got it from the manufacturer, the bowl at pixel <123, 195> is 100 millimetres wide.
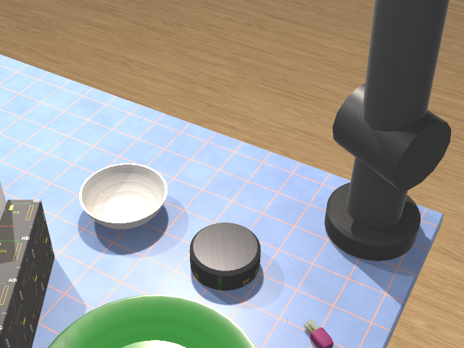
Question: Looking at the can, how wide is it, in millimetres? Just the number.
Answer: 74

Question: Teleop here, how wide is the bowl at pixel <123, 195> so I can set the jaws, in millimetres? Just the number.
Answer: 100

